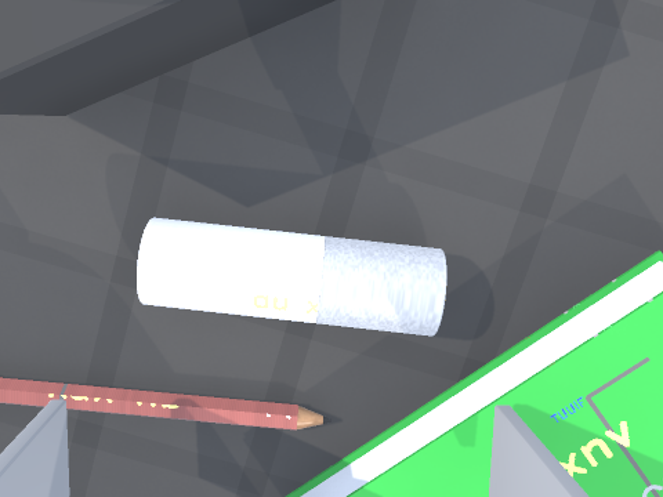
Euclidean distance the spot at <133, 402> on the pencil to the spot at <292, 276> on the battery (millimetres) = 58
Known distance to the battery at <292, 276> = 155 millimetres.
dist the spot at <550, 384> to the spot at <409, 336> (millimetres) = 39
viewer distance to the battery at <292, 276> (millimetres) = 155
